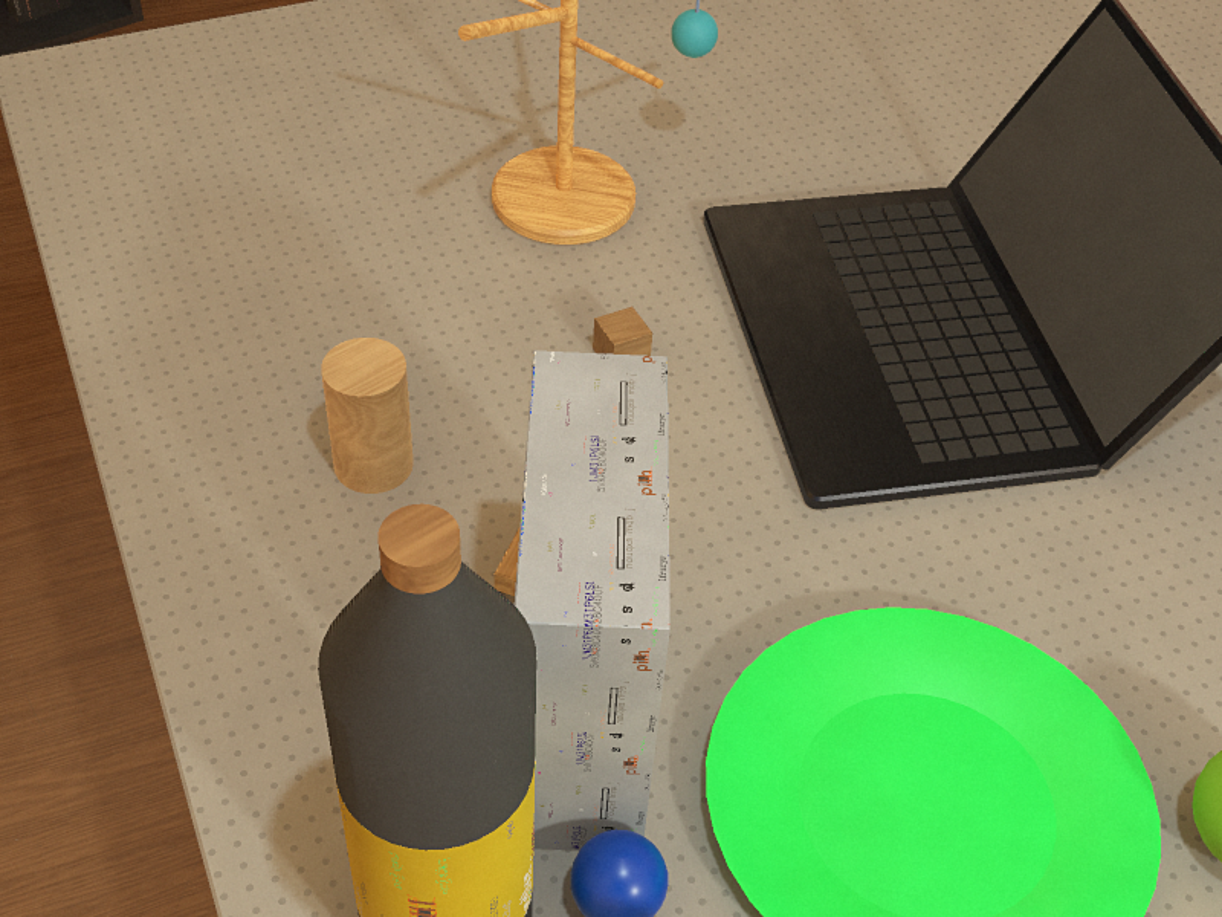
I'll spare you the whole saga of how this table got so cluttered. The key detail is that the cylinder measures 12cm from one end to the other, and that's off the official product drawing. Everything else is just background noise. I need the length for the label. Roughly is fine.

From what you told me, 12cm.

